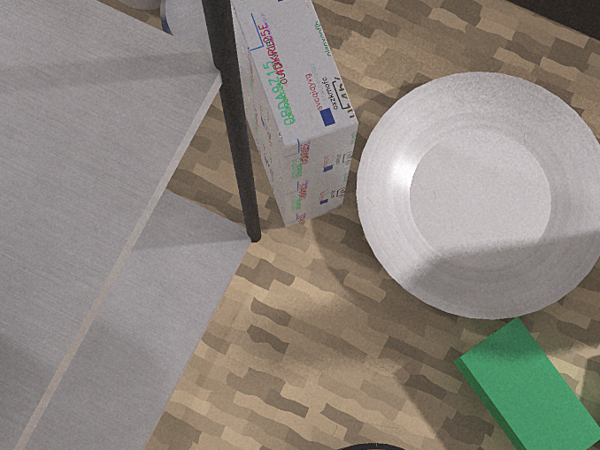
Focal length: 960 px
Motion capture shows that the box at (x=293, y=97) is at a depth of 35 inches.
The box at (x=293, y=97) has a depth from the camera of 35 inches.
